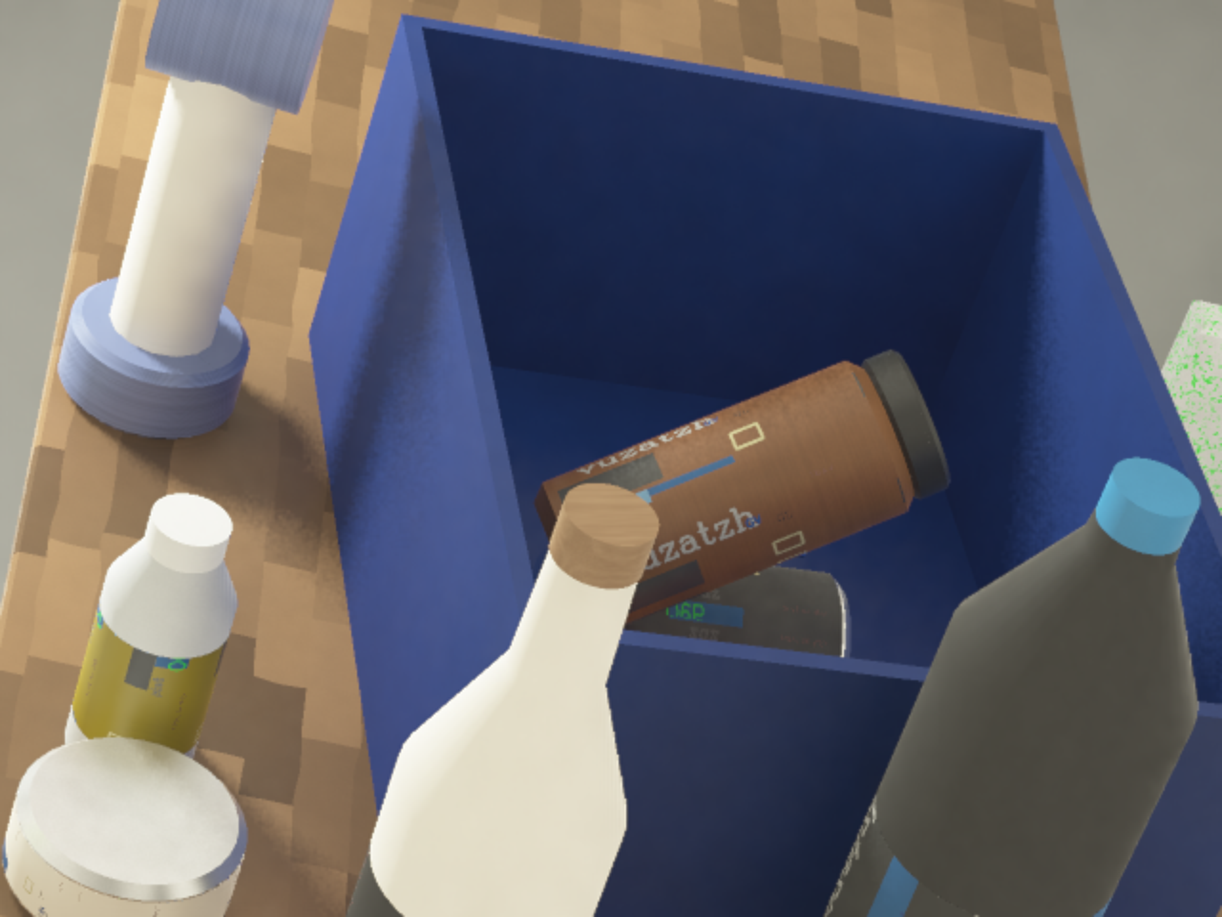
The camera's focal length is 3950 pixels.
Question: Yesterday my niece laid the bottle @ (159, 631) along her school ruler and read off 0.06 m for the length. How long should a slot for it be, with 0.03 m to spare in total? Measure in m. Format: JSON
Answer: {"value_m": 0.09}

